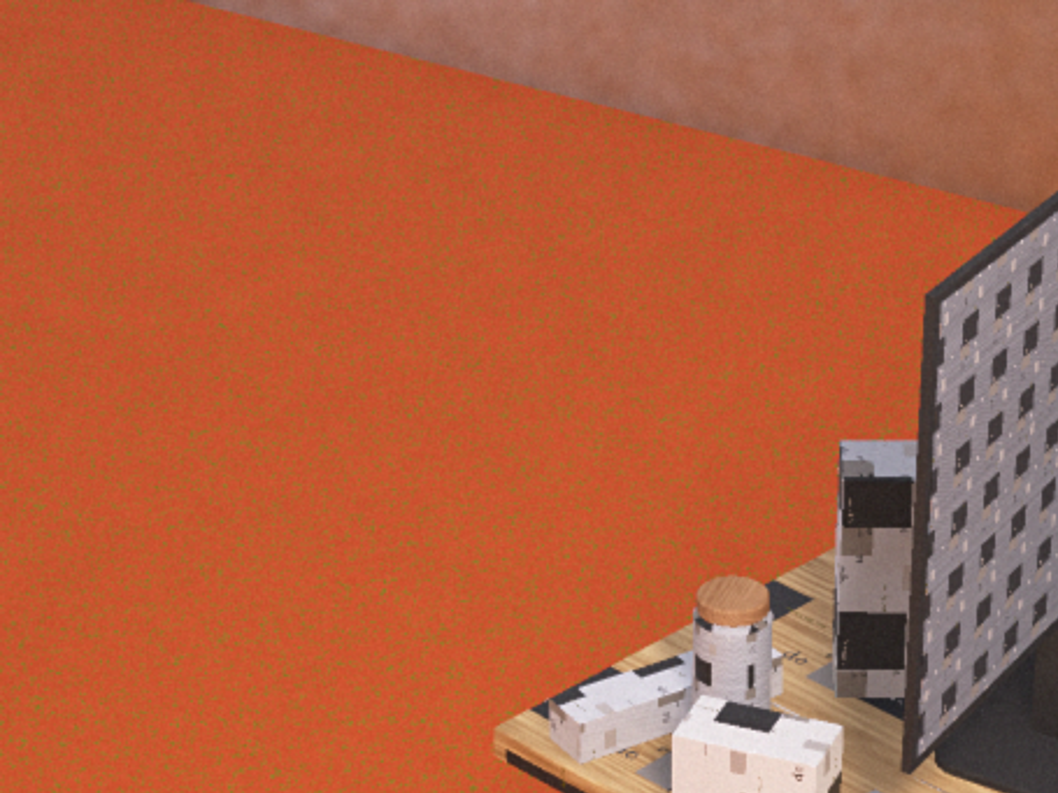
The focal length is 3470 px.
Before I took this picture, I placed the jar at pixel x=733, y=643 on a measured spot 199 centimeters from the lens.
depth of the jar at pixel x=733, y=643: 199 centimeters
